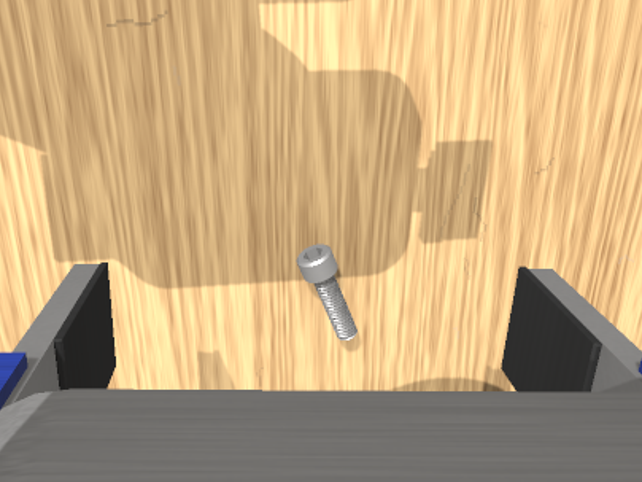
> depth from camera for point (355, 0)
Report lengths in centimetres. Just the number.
12
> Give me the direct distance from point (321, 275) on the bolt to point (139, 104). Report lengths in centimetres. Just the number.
6
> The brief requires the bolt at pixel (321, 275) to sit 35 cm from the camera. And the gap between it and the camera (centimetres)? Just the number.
14
